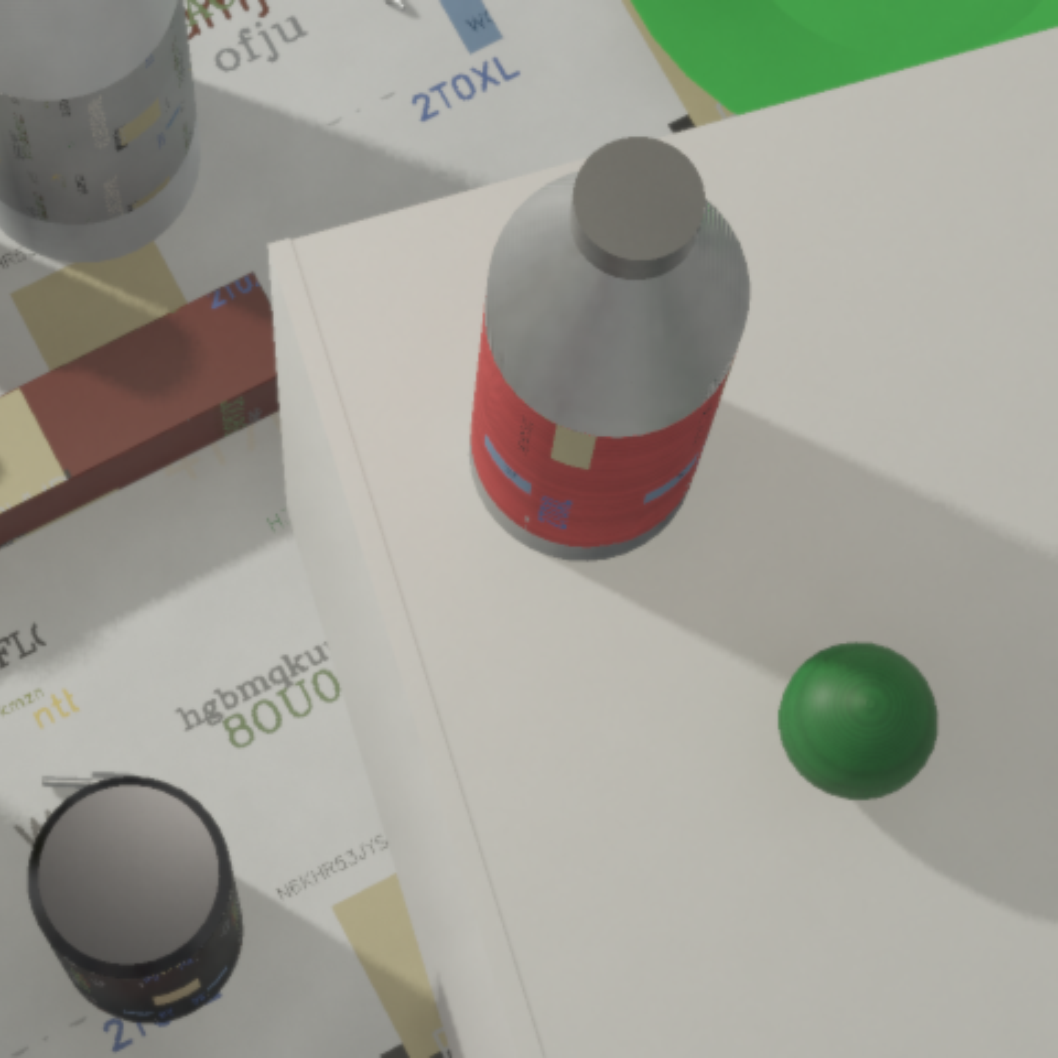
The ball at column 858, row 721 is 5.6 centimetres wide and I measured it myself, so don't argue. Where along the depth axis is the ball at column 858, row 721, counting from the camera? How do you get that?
Actual size ≈ 5.6 cm (from the question)
Endpoints: (802, 665), (913, 775)
Size in the image = √((913 - 802)² + (775 - 665)²) = 156 px
Focal length ≈ 3310 px
Distance = focal length · actual size / size in the image = 3310 · 5.6 / 156 = 118.8 cm
